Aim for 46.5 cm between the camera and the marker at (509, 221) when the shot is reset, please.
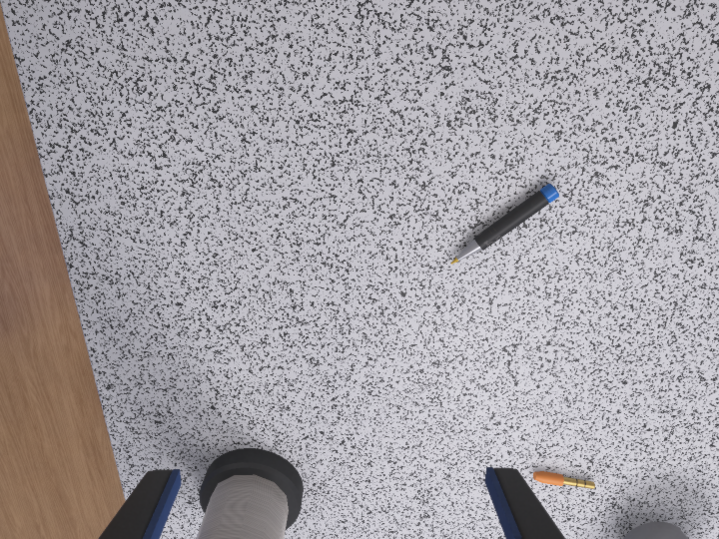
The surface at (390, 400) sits 44.2 cm from the camera.
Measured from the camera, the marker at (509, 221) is 36.6 cm away.
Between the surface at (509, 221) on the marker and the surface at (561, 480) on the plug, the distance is 24.8 cm.
